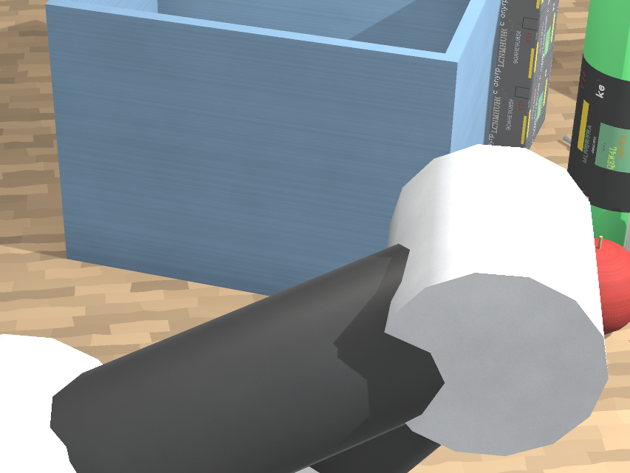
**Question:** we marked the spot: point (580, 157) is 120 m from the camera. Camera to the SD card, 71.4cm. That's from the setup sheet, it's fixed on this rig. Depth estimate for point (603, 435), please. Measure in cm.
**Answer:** 101cm

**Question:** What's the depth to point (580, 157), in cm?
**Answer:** That 120 m doesn't fit this picture. I'd estimate 117.7cm.

